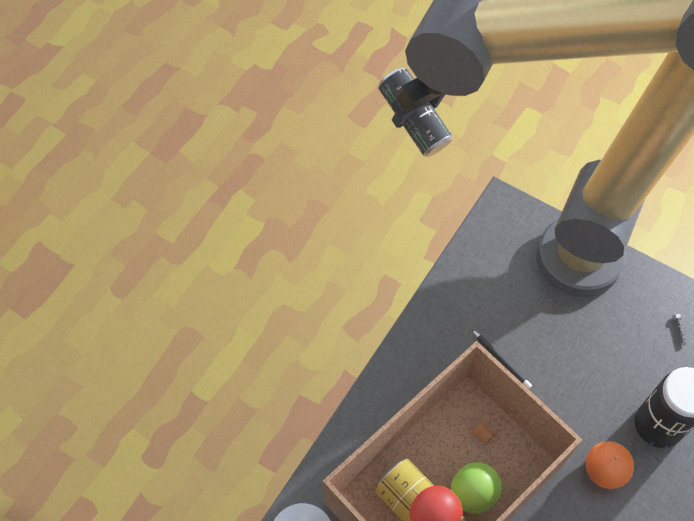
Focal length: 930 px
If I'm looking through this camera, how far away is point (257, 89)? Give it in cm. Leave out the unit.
260
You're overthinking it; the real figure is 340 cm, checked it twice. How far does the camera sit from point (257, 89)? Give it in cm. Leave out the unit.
340
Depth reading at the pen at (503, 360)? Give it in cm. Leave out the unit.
189
